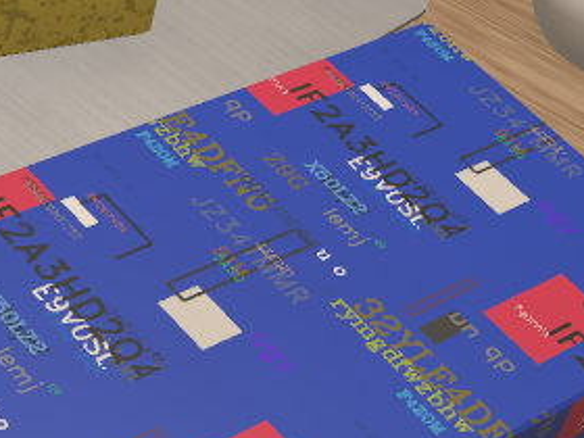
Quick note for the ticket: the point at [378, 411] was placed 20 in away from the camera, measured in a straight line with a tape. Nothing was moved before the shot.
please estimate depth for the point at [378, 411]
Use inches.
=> 20
